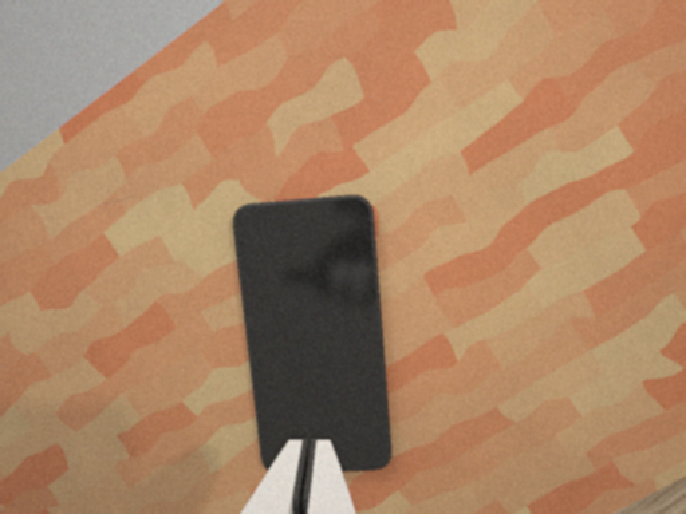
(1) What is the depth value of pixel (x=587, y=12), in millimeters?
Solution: about 200 mm
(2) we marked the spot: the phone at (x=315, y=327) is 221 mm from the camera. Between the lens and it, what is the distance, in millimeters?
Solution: 221 mm
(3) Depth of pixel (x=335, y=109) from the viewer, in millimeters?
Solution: about 213 mm
